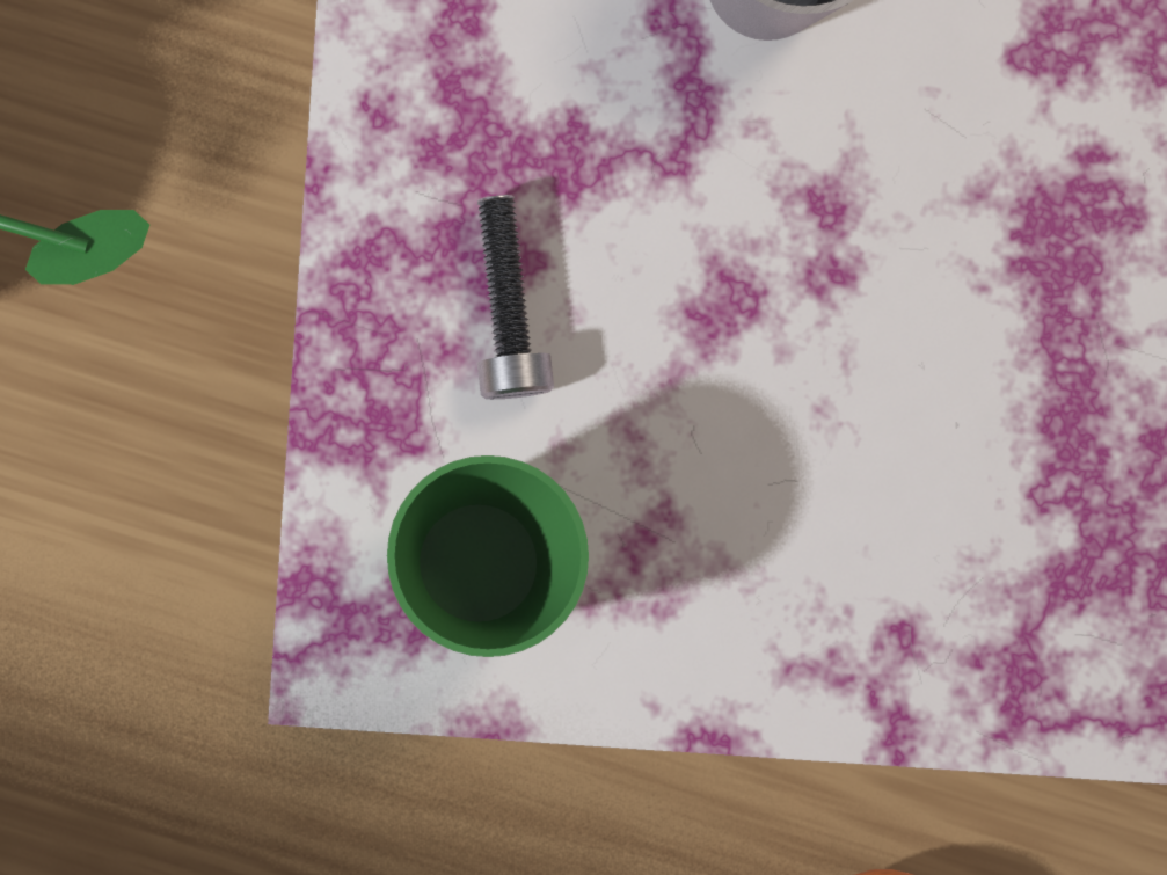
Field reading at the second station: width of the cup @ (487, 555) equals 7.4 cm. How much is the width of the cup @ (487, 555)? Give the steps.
Physical span ≈ 7.4 cm (from the question)
There's nothing to calculate: the width is 7.4 cm.
